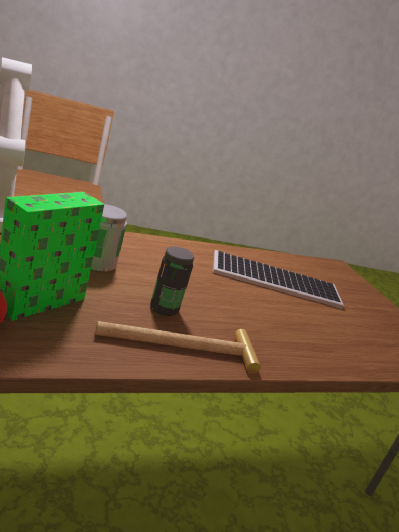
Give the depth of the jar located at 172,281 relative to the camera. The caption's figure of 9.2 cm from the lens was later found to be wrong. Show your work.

Physical size ~ 6.1 cm
Opposite edges: (157, 277), (186, 285)
Apparent size = sqrt((186 - 157)**2 + (285 - 277)**2) = 30 px
Focal length ~ 490 px
Depth = focal length * physical size / apparent size = 490 * 6.1 / 30 = 99.6 cm
